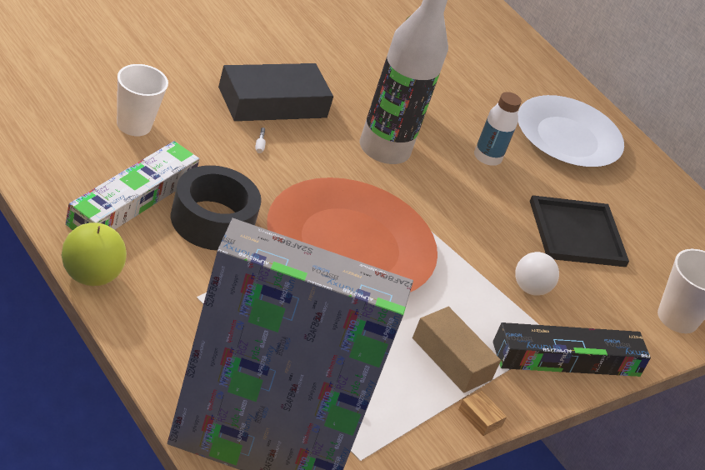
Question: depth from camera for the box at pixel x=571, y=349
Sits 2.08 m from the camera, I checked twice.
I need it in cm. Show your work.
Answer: Depth ≈ 208.0 cm, as given
No estimate is needed, so the answer is 208.0 cm.
